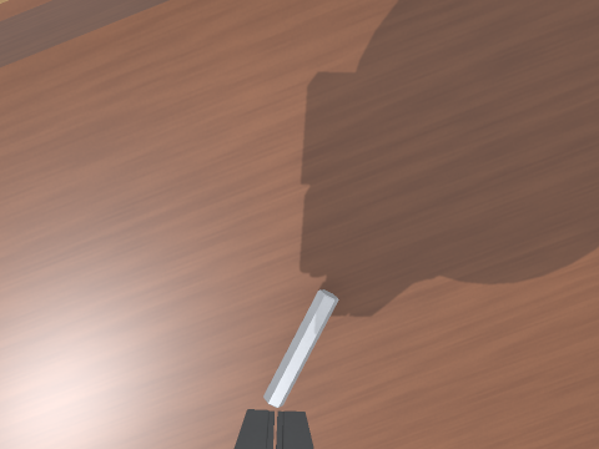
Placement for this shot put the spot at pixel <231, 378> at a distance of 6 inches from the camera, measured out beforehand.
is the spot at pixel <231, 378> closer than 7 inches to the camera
Yes

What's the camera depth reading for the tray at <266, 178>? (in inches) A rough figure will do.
6

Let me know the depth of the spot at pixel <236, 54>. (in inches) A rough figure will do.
5

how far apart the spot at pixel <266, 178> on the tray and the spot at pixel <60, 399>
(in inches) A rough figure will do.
3

